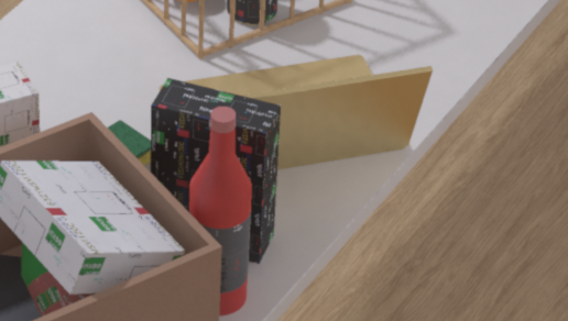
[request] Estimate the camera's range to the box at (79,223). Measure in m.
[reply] 2.92 m
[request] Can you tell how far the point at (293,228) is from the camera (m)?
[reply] 3.23 m
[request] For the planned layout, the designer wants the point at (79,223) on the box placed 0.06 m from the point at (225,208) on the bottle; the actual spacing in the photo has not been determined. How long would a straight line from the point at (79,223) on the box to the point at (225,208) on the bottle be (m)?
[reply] 0.18 m
